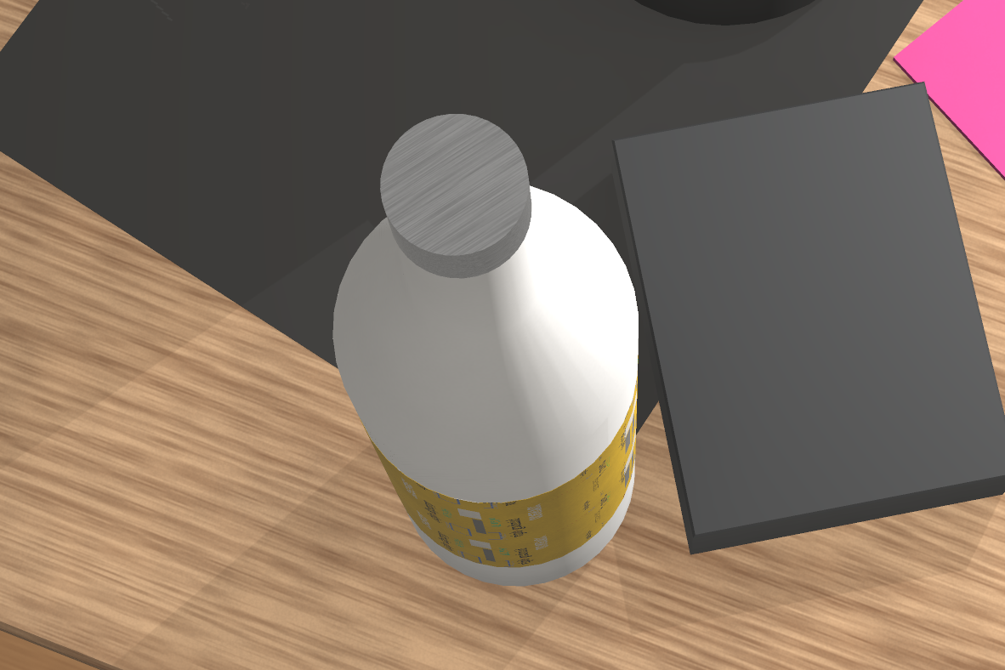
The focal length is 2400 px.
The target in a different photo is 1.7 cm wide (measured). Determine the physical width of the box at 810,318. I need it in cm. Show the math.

Depth: about 75.2 cm
Opposite edges: (649, 349), (973, 283)
Span in pixels = sqrt((973 - 649)^2 + (349 - 283)^2) = 331 px
True span = depth * span in pixels / focal length = 75.2 * 331 / 2400 = 10.4 cm
